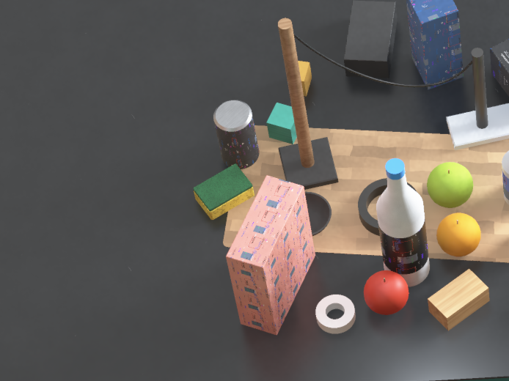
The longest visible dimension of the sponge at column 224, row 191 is 0.09 m.
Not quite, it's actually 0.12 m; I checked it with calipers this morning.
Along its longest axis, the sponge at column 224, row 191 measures 0.12 m.
